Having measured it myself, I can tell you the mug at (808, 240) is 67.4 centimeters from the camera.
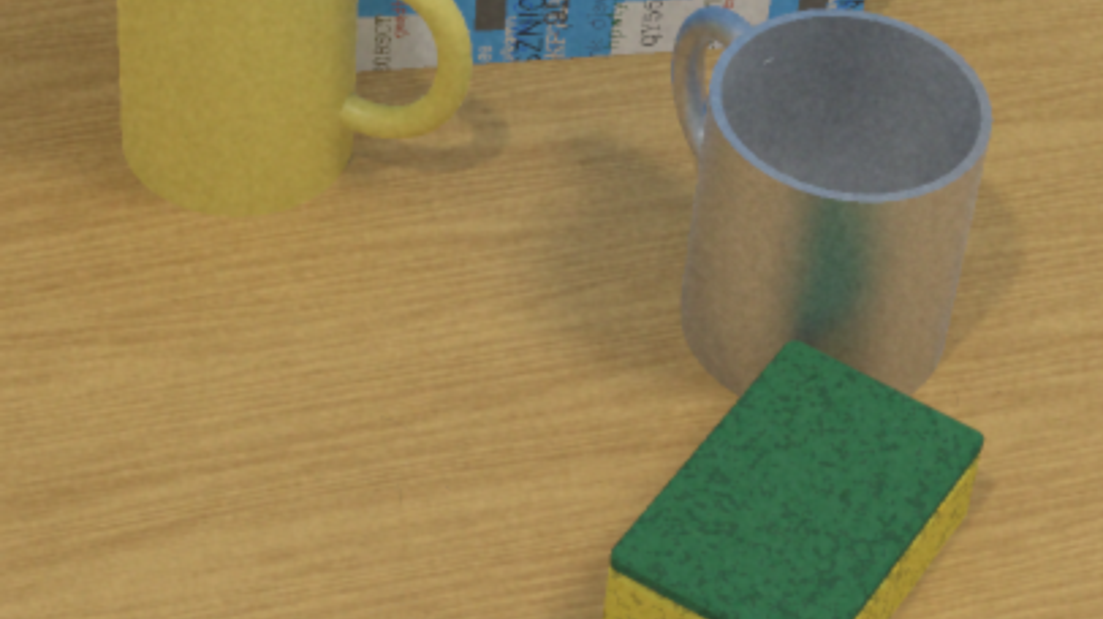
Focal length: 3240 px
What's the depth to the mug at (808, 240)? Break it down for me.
Depth ≈ 67.4 cm (given)
Answer: 67.4 cm
